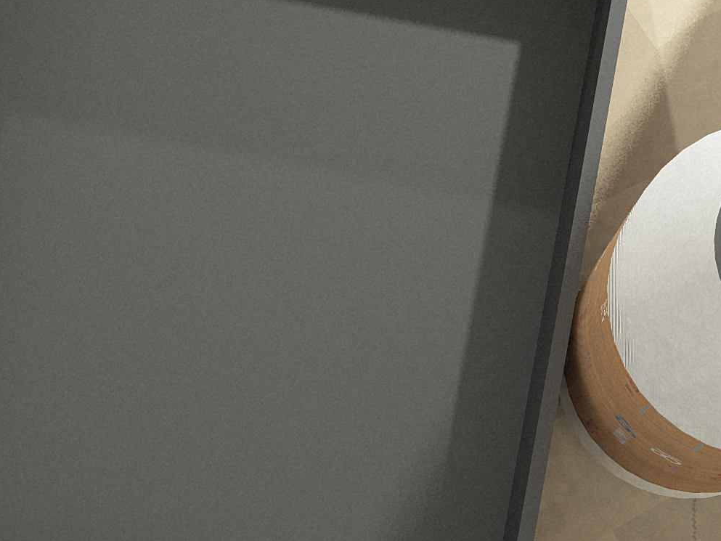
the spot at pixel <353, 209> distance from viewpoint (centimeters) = 46
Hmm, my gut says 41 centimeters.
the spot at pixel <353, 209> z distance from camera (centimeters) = 46
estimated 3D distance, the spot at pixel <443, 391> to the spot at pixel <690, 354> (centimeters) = 11
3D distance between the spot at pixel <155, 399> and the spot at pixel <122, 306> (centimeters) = 2
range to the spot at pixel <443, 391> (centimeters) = 45
